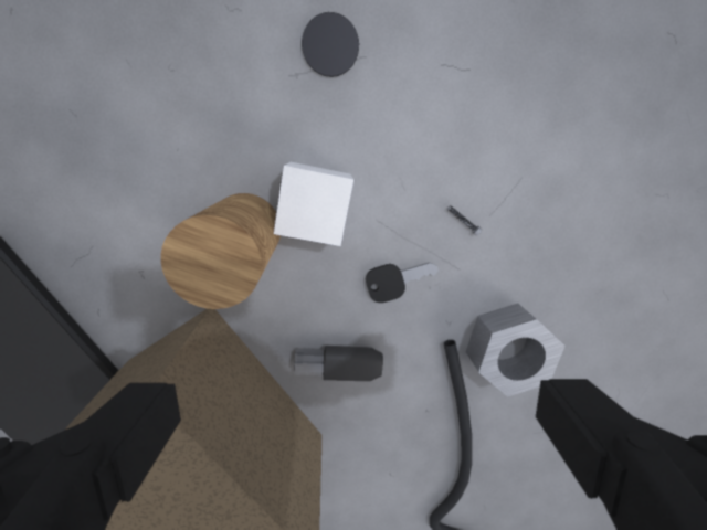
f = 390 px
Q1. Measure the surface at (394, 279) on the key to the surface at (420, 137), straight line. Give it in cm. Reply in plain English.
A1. That's roughly 6.9cm.

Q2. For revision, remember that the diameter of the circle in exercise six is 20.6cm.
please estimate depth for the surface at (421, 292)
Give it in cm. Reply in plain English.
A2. Somewhere near 20.4cm.

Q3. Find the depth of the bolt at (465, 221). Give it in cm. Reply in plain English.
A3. About 19cm.

